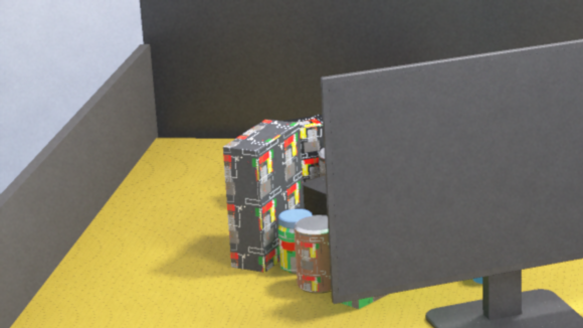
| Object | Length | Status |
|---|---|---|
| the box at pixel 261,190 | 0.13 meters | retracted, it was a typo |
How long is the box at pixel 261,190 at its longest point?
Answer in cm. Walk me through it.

Depth ≈ 298.0 cm
Edge pixels: (260, 123), (268, 269)
Span in the image = sqrt((268 - 260)^2 + (269 - 123)^2) = 146 px
Focal length ≈ 1770 px
Physical span = depth * span in the image / focal length = 298.0 * 146 / 1770 = 24.6 cm
